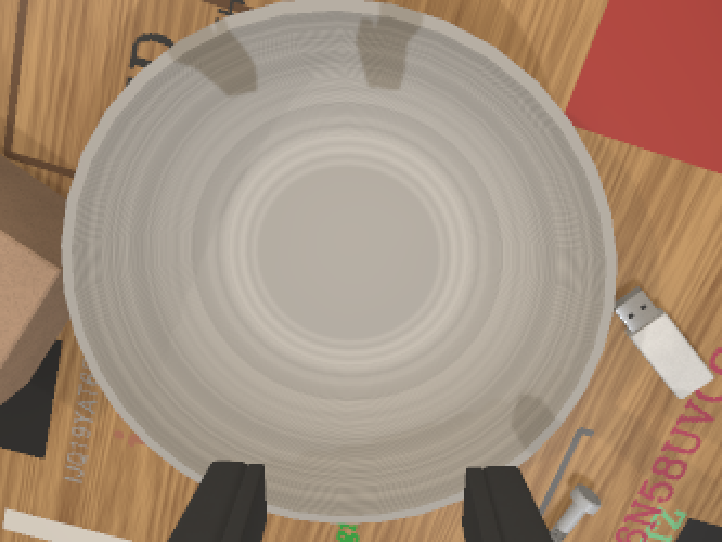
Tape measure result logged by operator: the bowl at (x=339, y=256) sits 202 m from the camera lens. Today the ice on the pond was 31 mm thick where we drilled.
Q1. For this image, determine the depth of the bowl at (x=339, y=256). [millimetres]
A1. That 202 m doesn't fit this picture. I'd estimate 202 mm.

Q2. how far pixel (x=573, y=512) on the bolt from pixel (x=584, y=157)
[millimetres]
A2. approximately 153 mm

